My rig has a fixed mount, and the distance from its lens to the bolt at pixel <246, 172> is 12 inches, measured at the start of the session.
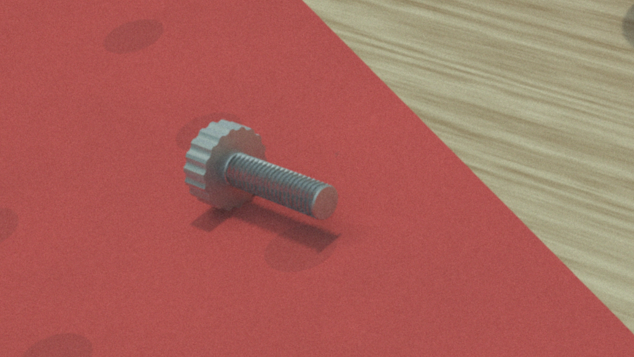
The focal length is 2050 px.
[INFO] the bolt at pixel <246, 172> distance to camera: 12 inches
